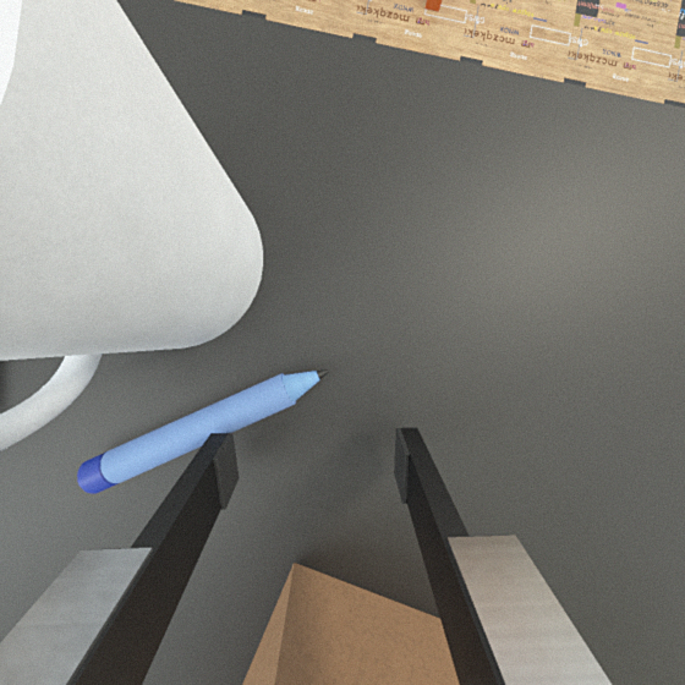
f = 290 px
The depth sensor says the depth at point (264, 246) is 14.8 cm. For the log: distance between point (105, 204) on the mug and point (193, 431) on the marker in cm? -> 10.8
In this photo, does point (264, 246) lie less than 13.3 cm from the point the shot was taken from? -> nope
